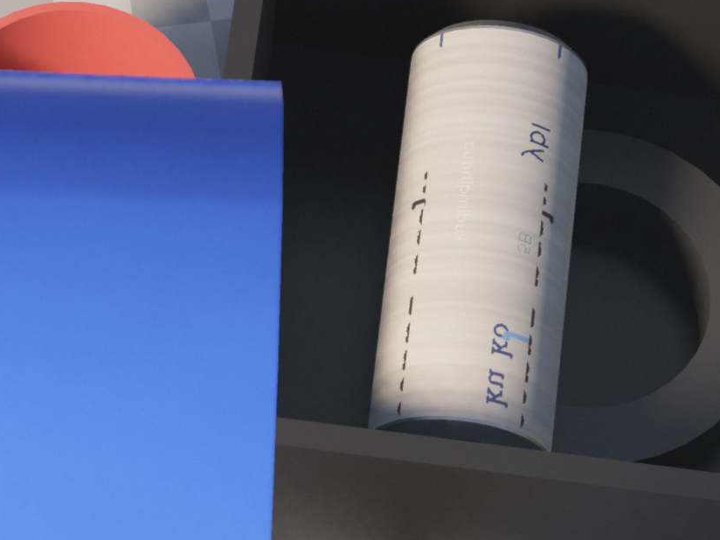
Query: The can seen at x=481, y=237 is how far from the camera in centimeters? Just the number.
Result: 110.4
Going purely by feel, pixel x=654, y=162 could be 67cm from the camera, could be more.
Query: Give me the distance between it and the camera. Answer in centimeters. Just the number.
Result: 118.2
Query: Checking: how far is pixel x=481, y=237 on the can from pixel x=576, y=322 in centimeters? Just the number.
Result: 8.7
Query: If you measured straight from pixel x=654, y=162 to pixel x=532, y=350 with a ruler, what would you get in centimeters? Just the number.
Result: 10.9
